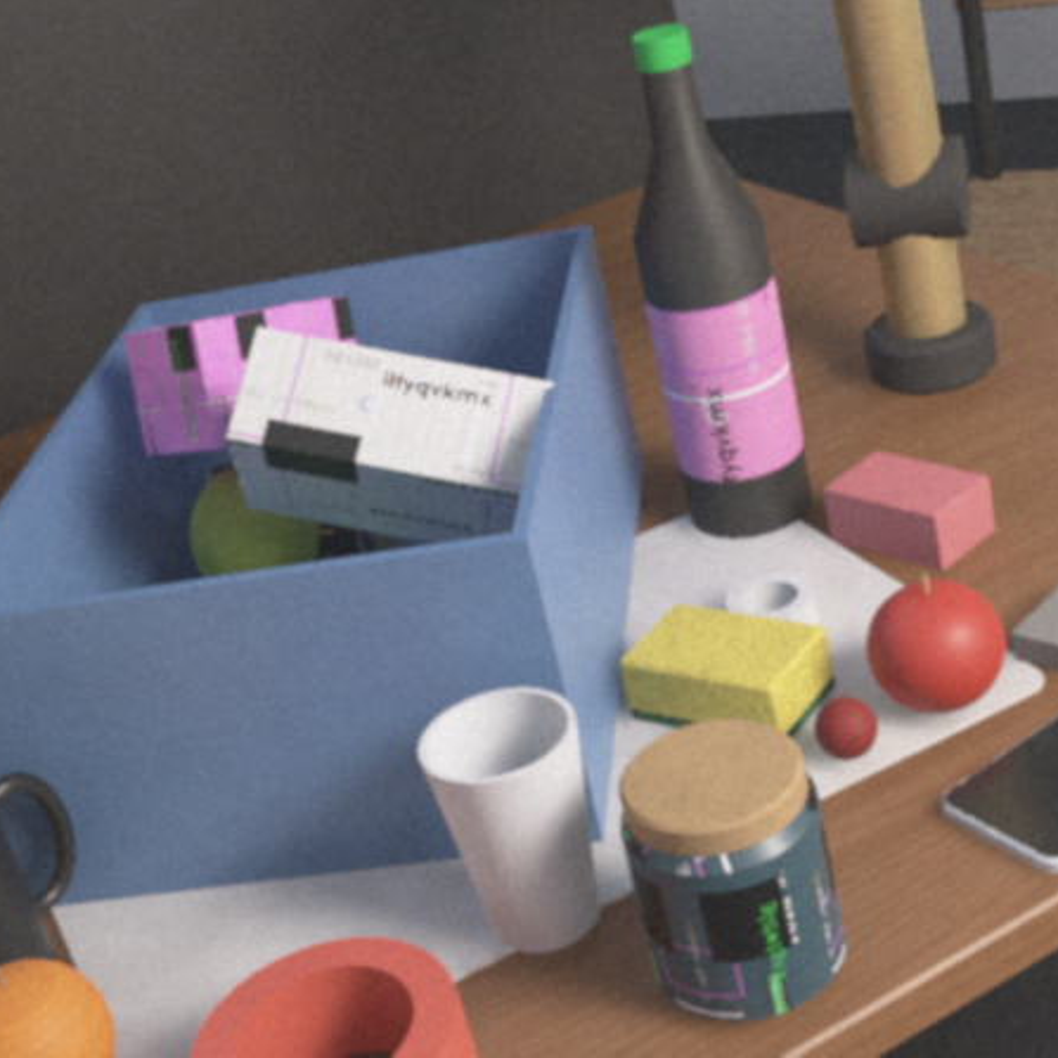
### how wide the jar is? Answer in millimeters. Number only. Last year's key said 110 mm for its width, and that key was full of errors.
79

